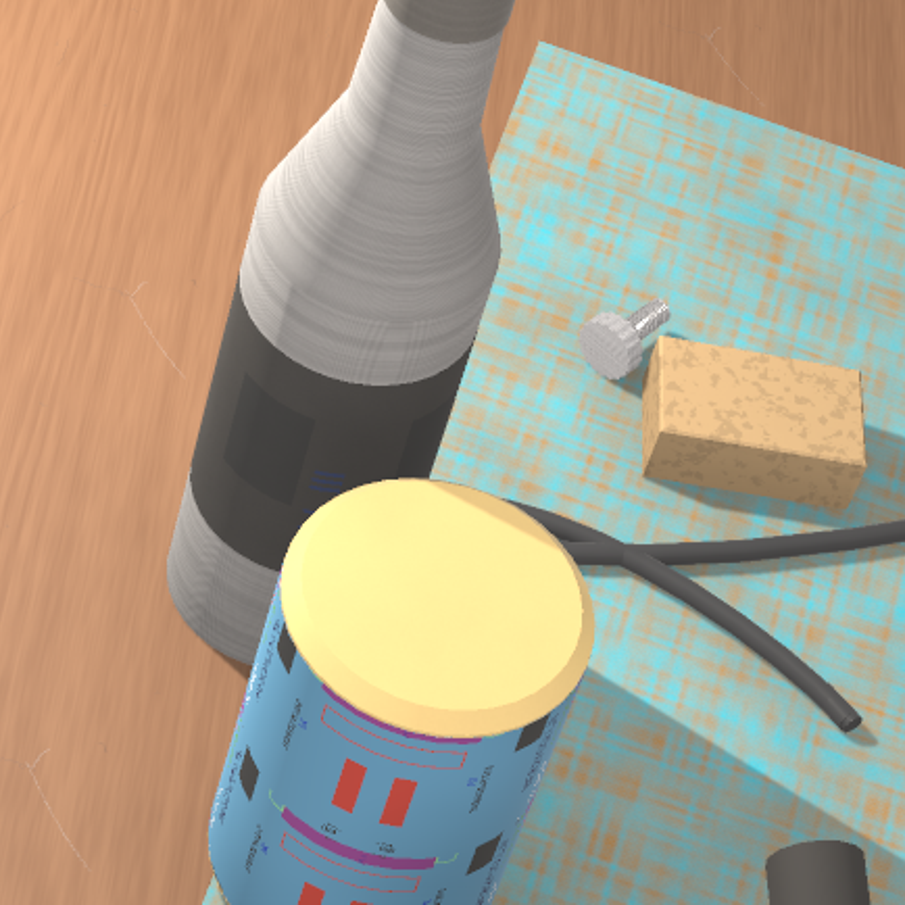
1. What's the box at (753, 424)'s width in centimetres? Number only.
4.1
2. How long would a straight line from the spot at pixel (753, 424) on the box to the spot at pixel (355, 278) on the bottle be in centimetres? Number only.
20.5
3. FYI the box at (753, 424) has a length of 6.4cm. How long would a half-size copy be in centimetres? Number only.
3.2
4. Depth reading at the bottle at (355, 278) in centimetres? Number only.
78.6
